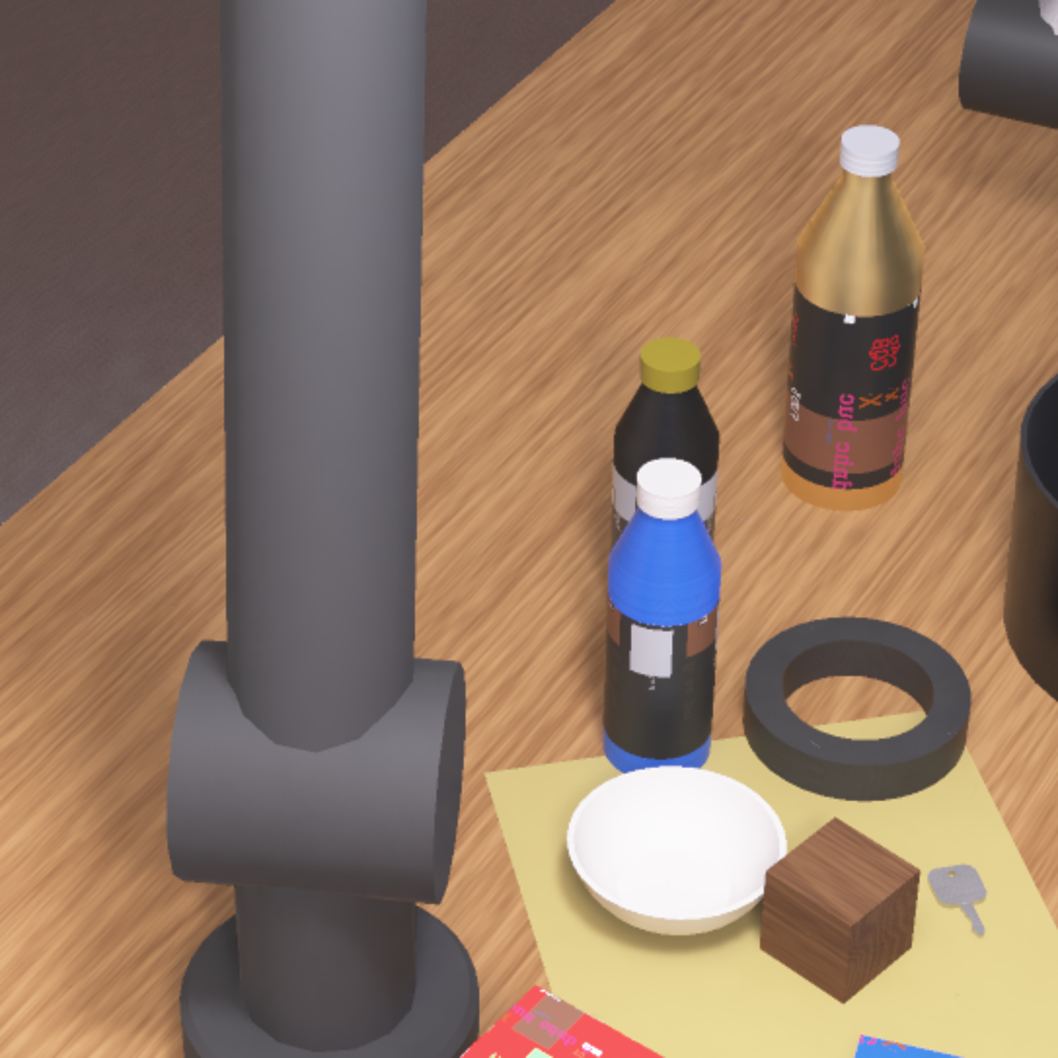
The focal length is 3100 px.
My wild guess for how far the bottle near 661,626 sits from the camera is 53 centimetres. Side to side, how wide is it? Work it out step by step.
Distance ≈ 148.2 cm
Edge pixels: (606, 614), (717, 618)
Size in the image = √((717 - 606)² + (618 - 614)²) = 111 px
Real size = distance × size in the image / focal length = 148.2 × 111 / 3100 = 5.3 cm
